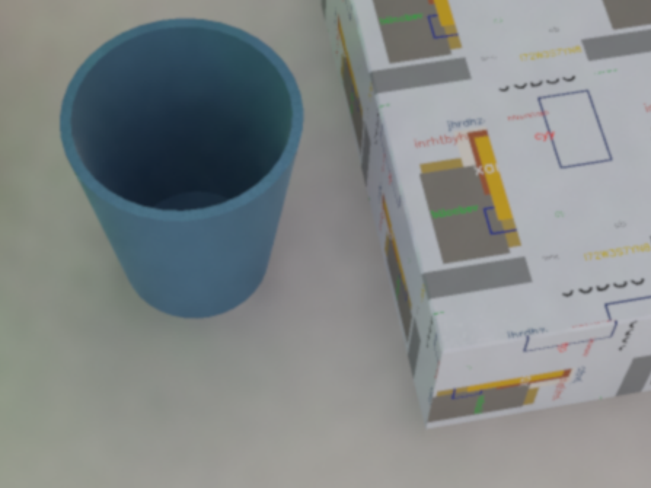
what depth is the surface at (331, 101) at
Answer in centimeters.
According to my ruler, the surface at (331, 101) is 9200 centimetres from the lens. Roughly 49.5 centimetres. The 9200 centimetres figure must have the wrong number or unit.
